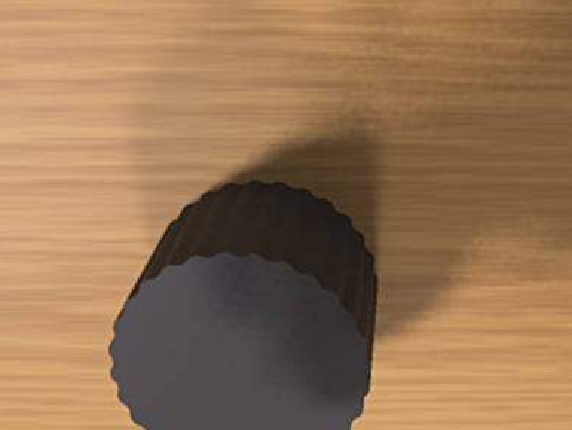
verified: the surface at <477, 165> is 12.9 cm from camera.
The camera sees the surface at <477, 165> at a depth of 12.9 cm.
